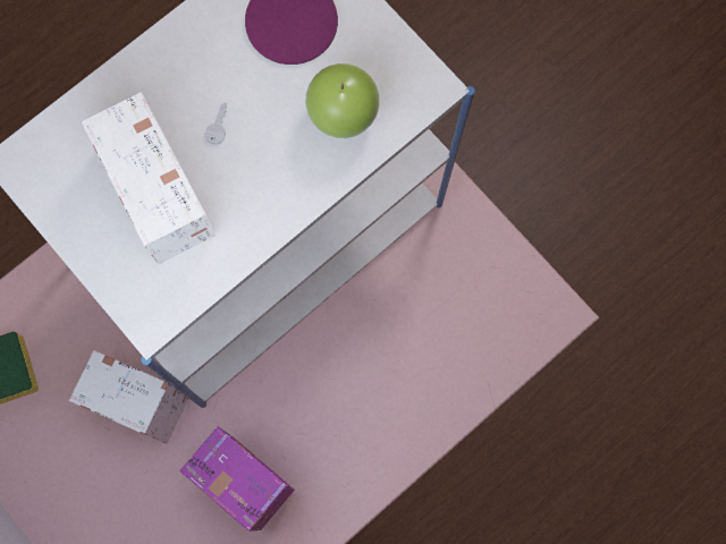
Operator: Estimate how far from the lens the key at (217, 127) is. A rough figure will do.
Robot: 105 cm
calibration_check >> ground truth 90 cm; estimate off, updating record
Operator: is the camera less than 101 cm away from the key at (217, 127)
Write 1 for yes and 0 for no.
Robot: 1
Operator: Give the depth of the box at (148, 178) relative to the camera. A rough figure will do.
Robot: 83 cm
